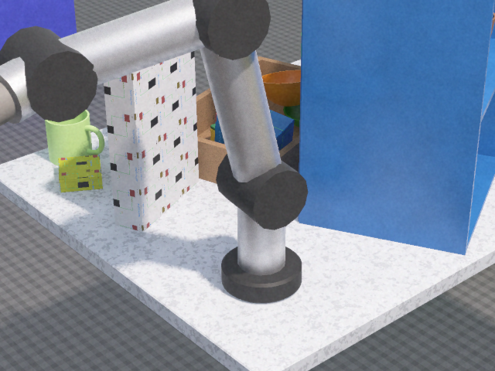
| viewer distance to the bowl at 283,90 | 1.99 m |
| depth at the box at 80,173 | 1.84 m |
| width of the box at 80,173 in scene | 0.07 m |
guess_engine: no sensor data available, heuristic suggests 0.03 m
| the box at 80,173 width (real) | 0.07 m |
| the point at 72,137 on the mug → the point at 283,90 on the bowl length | 0.41 m |
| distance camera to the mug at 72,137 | 1.89 m |
